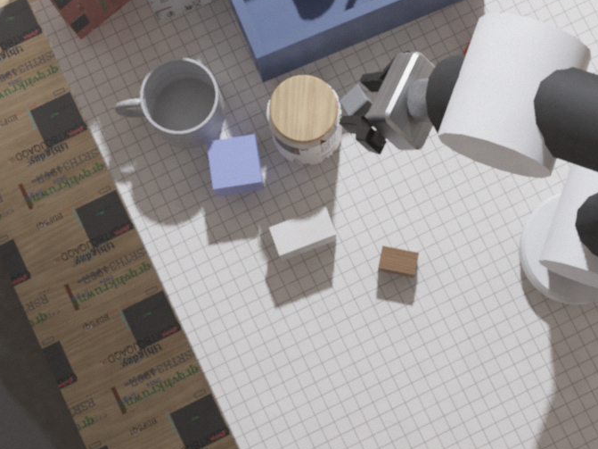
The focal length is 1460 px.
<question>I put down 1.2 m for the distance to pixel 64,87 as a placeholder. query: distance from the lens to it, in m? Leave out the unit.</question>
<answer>2.47</answer>
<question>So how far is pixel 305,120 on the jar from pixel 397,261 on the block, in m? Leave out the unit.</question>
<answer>0.21</answer>
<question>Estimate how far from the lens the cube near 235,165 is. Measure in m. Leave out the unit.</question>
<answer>1.73</answer>
